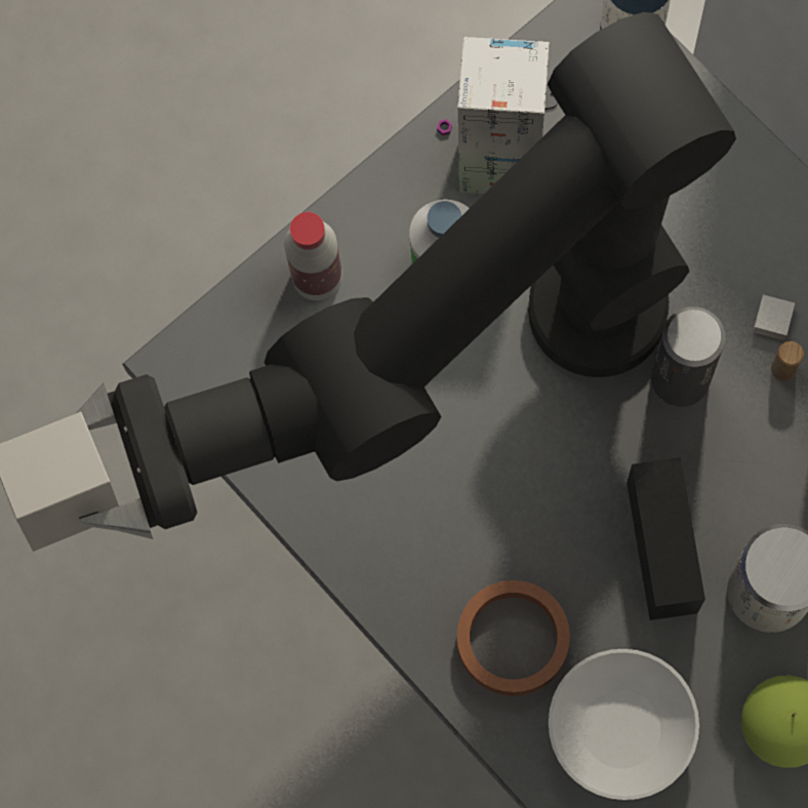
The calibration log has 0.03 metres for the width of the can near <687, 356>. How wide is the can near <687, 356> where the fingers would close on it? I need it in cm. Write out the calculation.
Real span = 3.0 cm (given)
There's nothing to calculate: the width is 3.0 cm.
